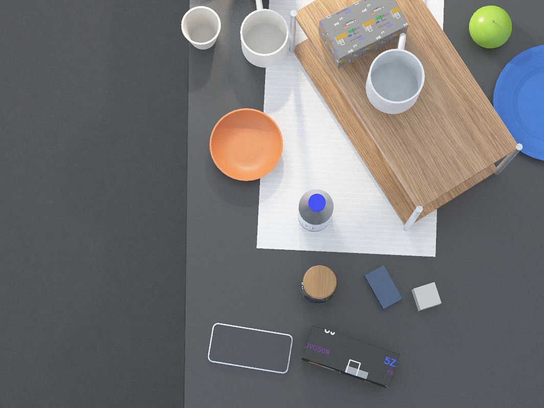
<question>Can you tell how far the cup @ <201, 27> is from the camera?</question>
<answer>9 ft</answer>
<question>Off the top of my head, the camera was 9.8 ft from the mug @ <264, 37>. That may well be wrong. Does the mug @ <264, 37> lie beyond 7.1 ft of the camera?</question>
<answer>yes</answer>
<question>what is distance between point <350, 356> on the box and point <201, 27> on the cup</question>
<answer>2.2 ft</answer>
